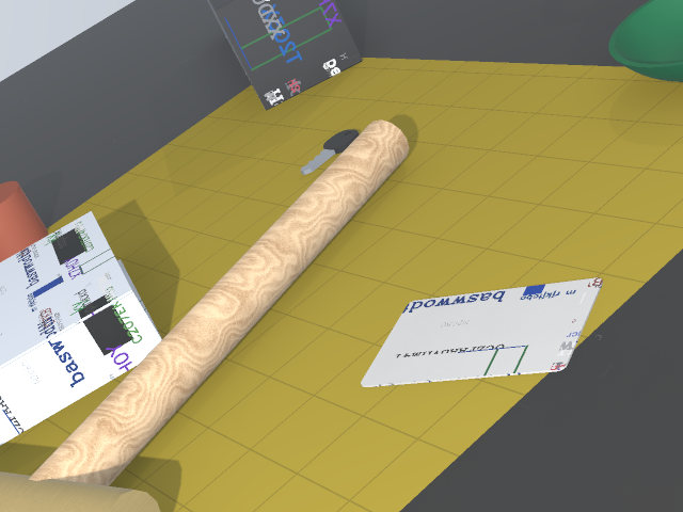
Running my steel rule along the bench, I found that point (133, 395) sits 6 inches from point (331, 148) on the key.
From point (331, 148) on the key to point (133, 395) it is 6 inches.
